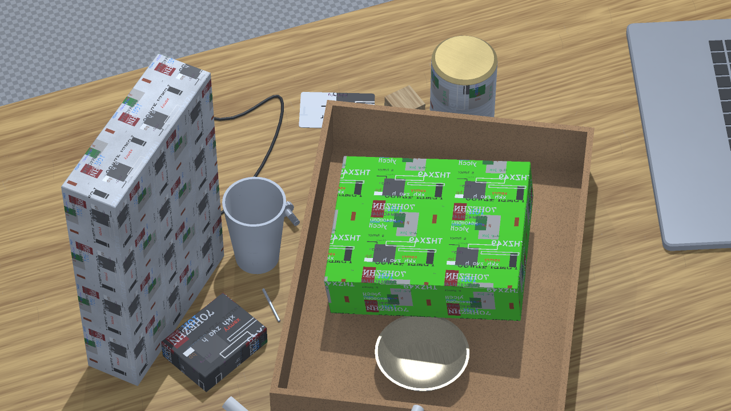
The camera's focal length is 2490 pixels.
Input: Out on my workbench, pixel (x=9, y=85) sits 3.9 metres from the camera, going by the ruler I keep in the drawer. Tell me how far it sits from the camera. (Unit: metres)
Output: 3.9 metres, going by the figure you gave.
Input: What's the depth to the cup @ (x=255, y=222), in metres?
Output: The camera is 2.82 metres from the cup @ (x=255, y=222).
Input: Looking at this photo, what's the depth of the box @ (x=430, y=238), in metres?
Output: 2.72 metres.
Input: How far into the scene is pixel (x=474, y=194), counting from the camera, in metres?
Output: 2.75 metres.
